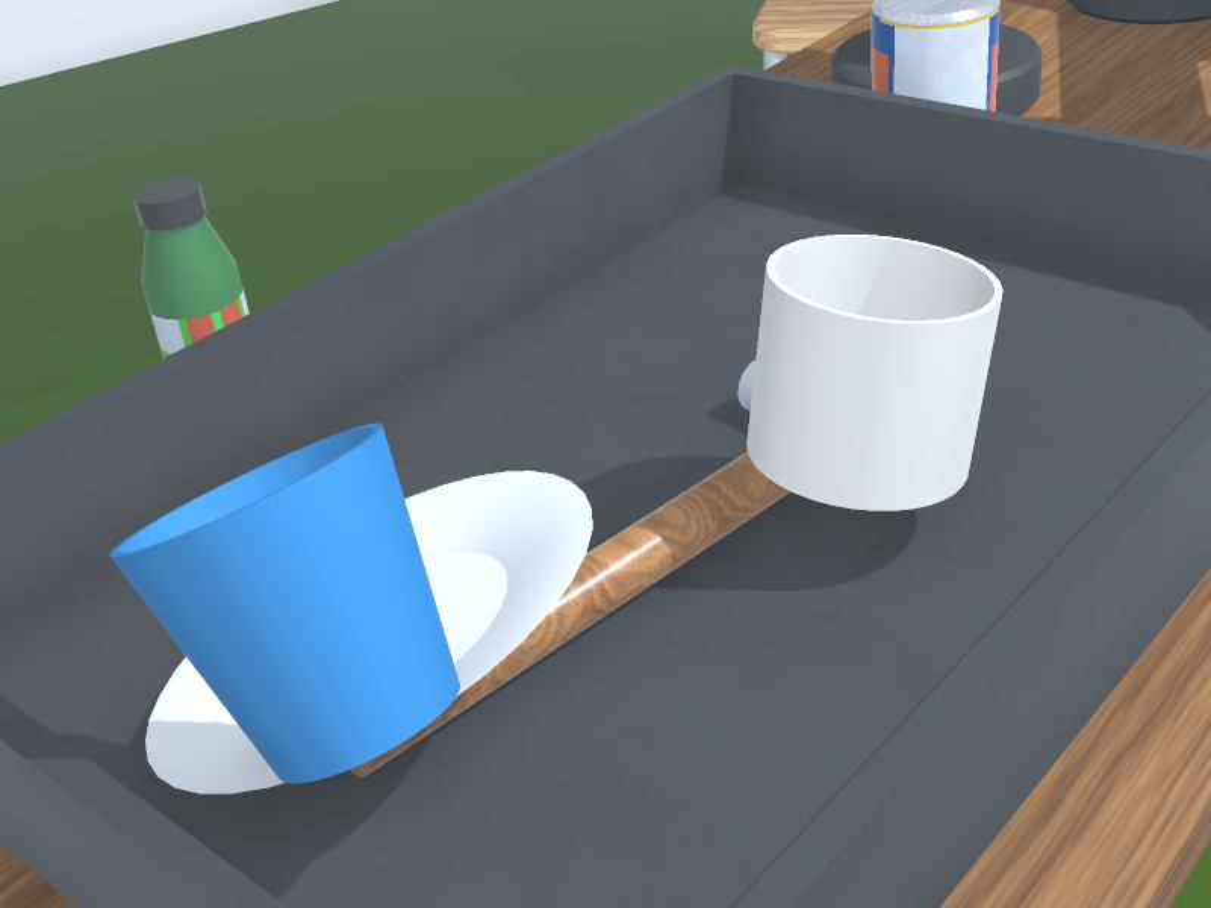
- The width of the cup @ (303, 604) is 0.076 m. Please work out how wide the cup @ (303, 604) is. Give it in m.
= 0.076
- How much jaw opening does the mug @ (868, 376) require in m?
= 0.09
